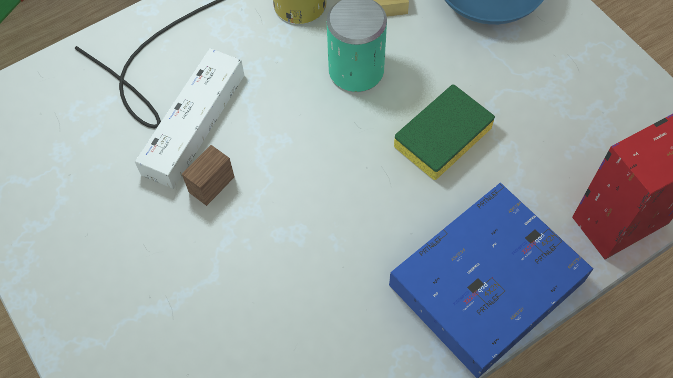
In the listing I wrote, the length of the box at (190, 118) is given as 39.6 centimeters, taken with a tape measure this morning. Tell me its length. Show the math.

Physical size = 39.6 cm (from the question)
Answer: 39.6 cm
